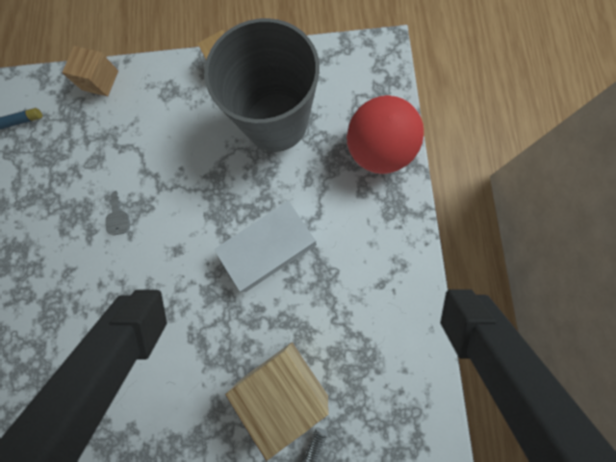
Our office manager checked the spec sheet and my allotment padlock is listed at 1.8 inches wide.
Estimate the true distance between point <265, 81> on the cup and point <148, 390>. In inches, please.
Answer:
12 inches
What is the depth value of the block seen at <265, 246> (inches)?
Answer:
12.4 inches
